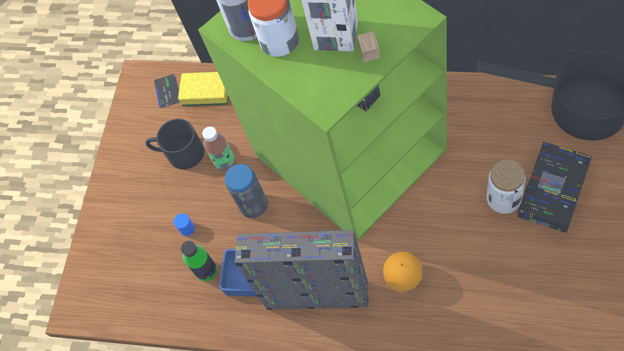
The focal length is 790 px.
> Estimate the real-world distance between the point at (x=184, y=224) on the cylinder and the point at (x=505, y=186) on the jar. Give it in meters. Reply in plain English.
0.68 m
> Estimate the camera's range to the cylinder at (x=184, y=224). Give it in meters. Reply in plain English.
About 1.72 m from the camera.
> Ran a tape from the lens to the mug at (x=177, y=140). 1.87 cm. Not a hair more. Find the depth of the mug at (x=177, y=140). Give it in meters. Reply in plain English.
About 1.87 m, going by the photo. Is 1.87 cm a typo?
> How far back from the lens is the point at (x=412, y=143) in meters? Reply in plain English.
Roughly 1.59 m.
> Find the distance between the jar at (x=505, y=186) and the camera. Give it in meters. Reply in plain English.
Roughly 1.56 m.
